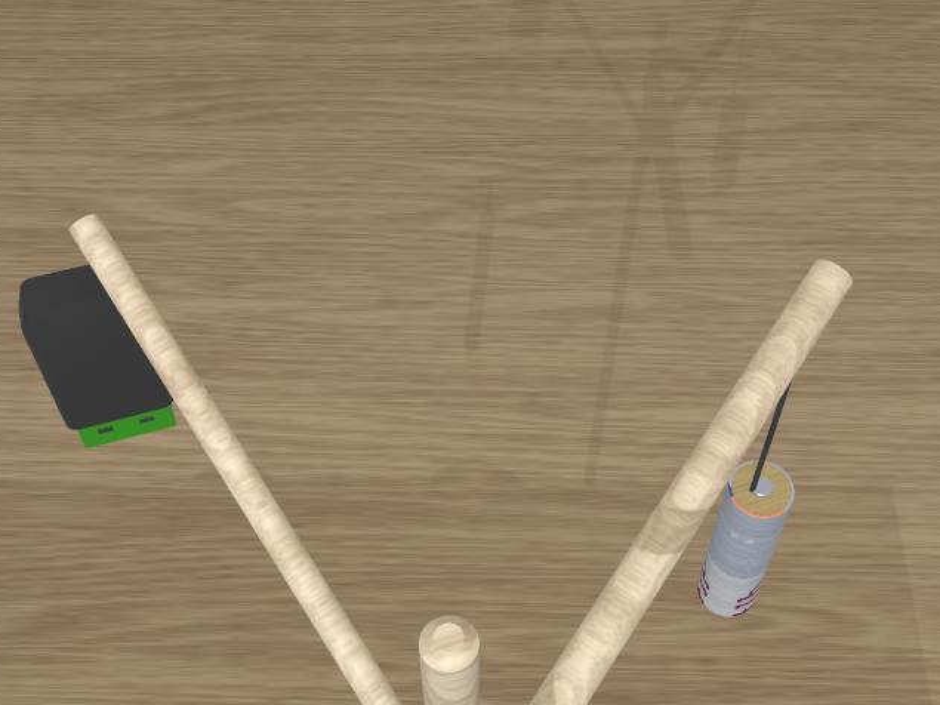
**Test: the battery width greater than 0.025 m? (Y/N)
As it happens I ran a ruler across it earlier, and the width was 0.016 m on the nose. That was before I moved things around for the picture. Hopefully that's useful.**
N

